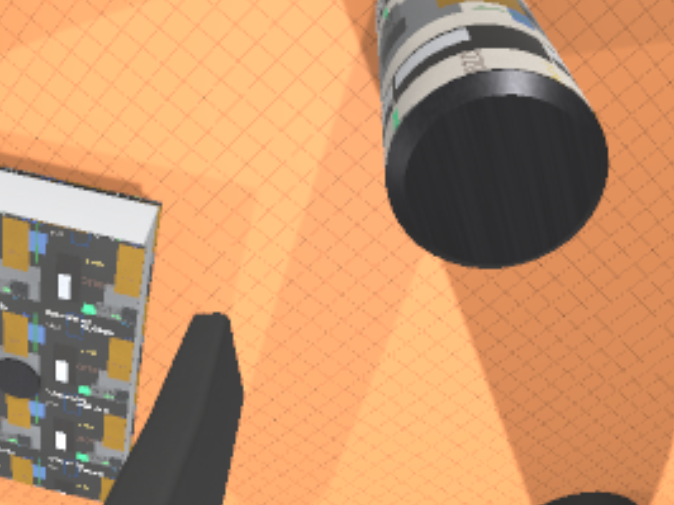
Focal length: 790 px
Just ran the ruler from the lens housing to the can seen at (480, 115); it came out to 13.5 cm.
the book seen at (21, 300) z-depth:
26.5 cm.
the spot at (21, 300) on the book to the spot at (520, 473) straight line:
23.1 cm.
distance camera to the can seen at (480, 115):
13.5 cm.
